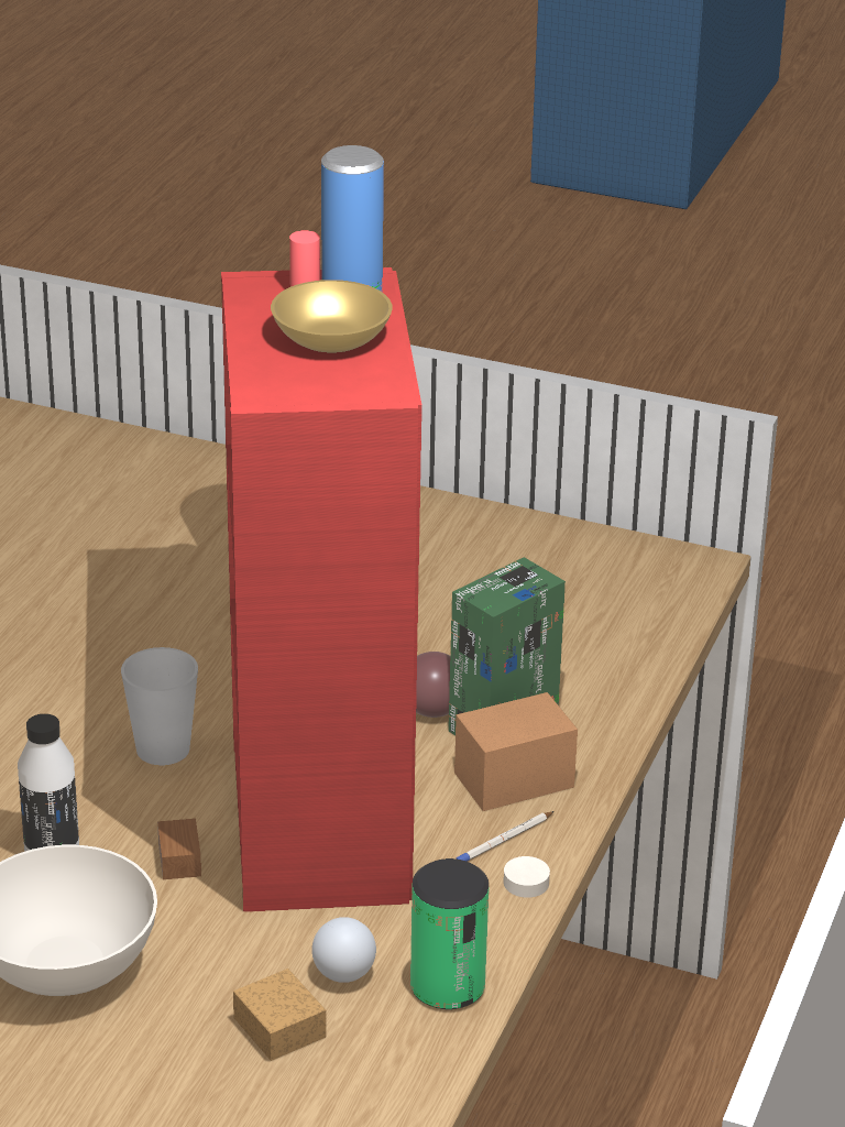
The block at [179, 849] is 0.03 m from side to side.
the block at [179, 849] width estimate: 0.03 m
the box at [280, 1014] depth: 1.87 m
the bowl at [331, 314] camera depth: 1.88 m
